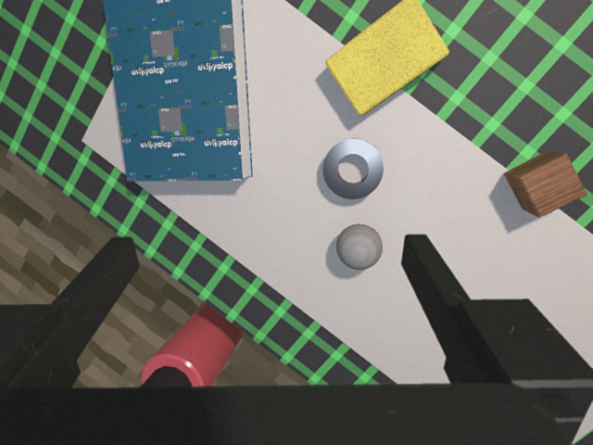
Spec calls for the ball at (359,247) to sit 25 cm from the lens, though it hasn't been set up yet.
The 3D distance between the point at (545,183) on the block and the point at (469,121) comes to 9.1 cm.
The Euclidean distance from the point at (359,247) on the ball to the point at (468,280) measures 13.5 cm.
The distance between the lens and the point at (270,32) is 38.3 cm.
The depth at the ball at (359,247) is 36.9 cm.
